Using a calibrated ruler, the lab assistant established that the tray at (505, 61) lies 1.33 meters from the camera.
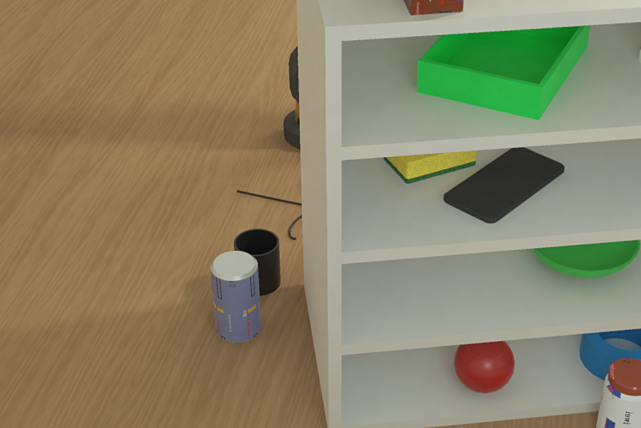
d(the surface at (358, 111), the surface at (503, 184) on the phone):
0.23 meters
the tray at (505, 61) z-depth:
1.33 meters
